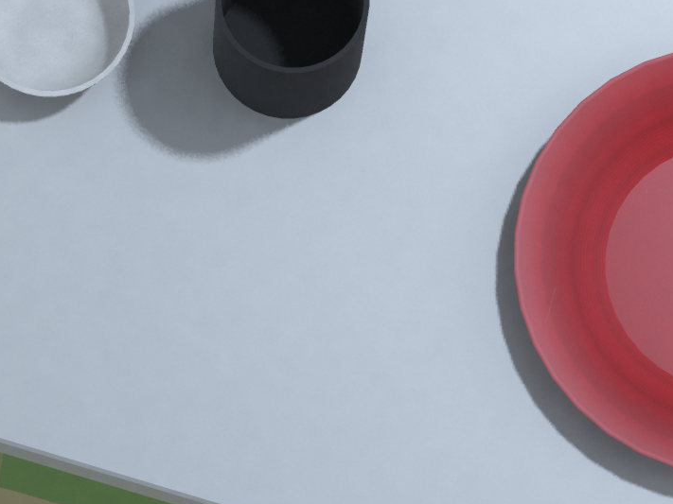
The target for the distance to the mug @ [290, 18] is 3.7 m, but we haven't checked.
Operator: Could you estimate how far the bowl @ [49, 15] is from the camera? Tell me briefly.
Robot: 3.06 m from the camera.
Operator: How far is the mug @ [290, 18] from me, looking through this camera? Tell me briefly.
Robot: 3.07 m from the camera.
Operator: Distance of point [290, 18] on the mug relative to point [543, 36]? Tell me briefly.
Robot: That's roughly 0.14 m.
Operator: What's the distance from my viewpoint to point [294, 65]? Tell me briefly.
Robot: Roughly 3.06 m from the viewpoint.
